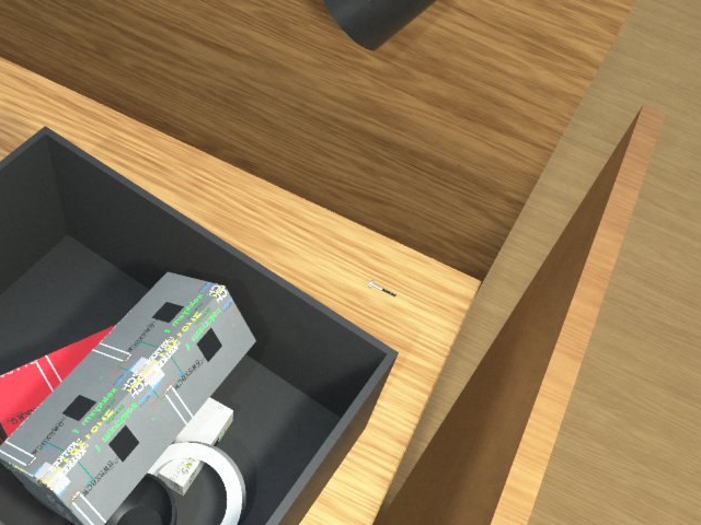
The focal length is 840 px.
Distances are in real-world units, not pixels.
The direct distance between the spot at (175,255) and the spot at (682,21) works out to 232.8 cm.
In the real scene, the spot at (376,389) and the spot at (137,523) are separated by 24.1 cm, point to point.
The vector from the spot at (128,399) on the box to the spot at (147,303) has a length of 10.7 cm.
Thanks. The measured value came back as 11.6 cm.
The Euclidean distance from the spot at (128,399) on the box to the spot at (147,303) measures 11.6 cm.
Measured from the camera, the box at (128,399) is 69.5 cm away.
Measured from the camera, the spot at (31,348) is 91.9 cm away.
